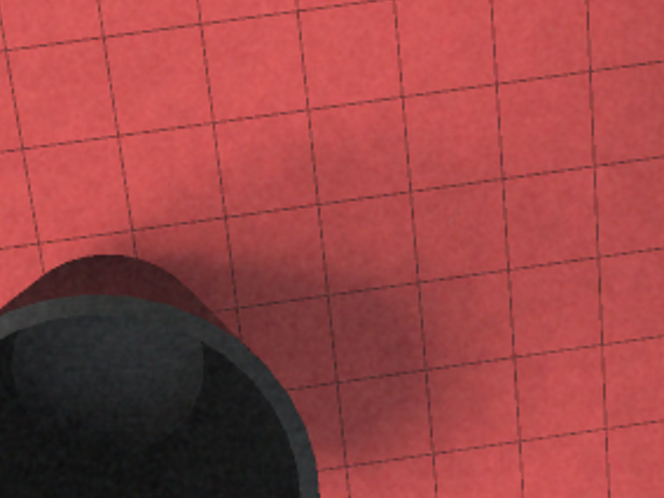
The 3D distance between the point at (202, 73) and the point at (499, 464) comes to 109mm.
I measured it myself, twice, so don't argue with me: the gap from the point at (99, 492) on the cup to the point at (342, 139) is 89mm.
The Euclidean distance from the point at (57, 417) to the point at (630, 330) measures 127mm.
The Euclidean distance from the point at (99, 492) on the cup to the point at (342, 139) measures 89mm.
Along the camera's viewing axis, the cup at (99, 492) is 253mm out.
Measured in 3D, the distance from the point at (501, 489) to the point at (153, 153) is 109mm.
